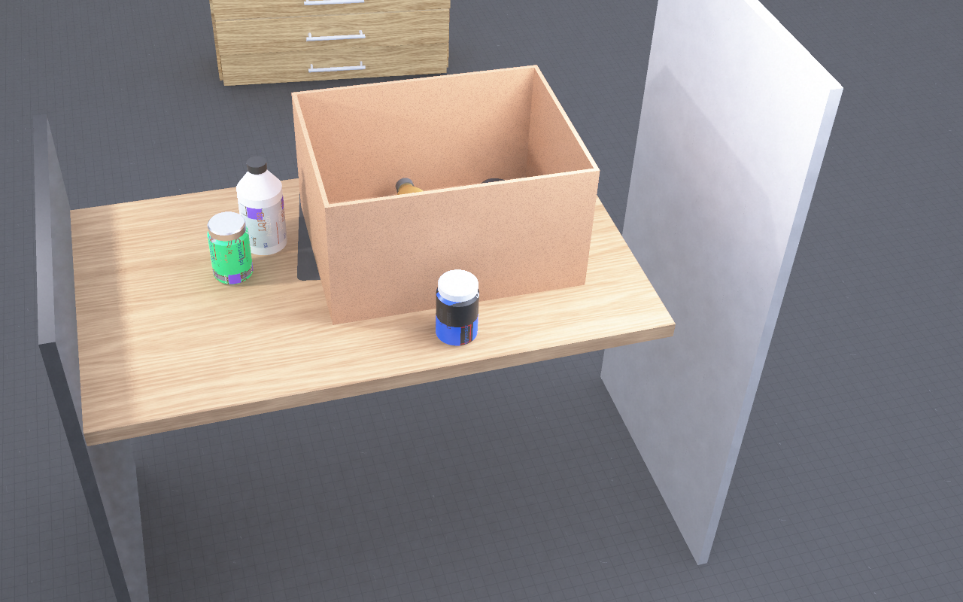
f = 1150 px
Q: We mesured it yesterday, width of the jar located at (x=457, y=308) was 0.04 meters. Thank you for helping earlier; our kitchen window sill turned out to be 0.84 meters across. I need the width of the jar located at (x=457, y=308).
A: 0.04 meters.
